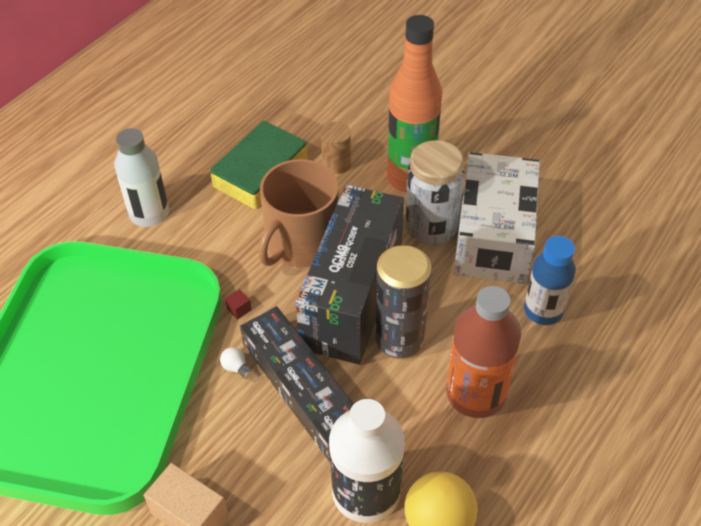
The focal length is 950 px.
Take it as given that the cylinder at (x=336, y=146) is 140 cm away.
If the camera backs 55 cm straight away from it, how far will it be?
195 cm
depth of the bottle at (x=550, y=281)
119.7 cm
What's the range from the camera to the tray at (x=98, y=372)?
122.4 cm
